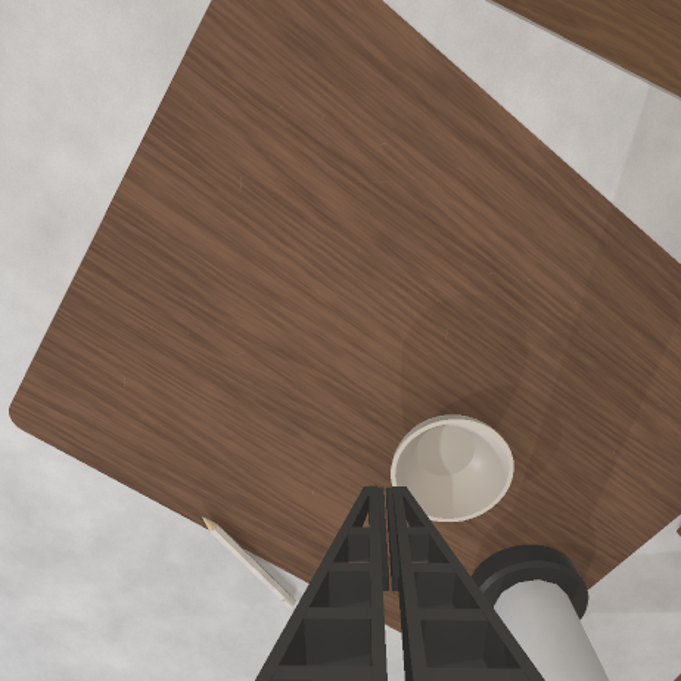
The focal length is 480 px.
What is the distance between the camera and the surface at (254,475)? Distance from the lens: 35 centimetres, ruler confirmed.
35 centimetres
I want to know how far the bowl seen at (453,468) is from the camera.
33.8 centimetres
